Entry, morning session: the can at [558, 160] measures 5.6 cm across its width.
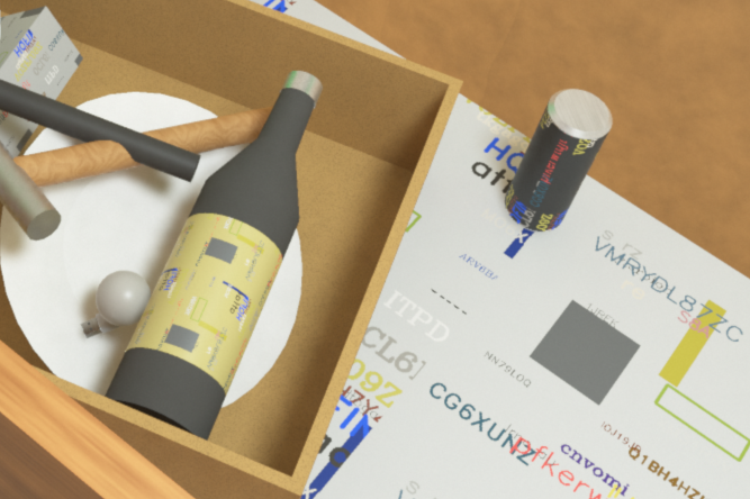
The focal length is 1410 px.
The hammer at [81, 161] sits 110.6 cm from the camera.
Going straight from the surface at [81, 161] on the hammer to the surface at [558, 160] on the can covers 42.7 cm.
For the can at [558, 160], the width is 5.6 cm.
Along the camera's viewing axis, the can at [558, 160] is 124.2 cm out.
